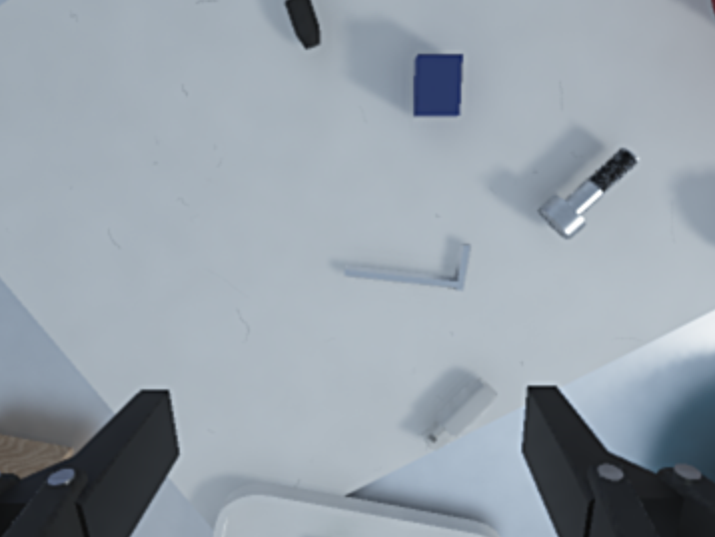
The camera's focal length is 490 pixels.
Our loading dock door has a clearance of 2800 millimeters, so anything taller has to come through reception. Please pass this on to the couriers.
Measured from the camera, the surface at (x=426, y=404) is 293 millimeters away.
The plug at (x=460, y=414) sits 282 millimeters from the camera.
